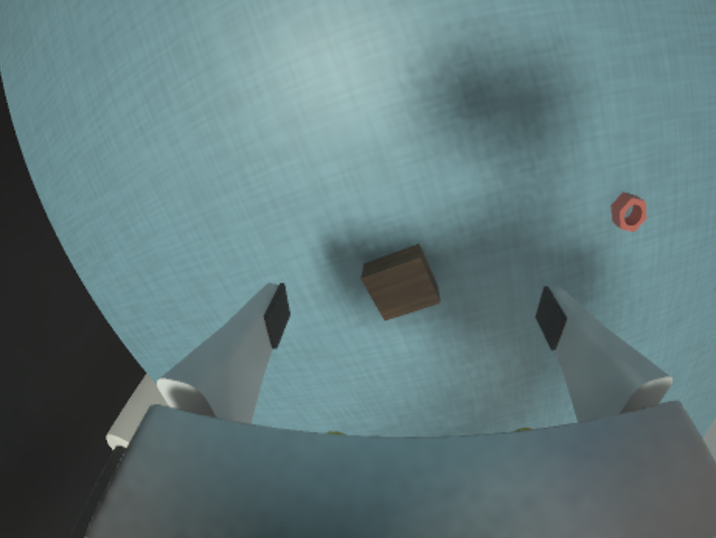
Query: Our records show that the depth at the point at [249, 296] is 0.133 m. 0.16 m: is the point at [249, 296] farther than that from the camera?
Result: No
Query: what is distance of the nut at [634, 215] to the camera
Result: 0.093 m
